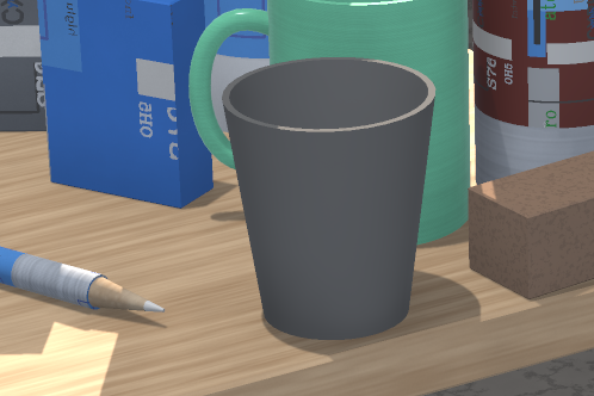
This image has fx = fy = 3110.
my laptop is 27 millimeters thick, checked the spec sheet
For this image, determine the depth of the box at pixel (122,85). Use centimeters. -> 142 cm.
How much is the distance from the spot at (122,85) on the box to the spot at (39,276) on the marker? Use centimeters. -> 13 cm.
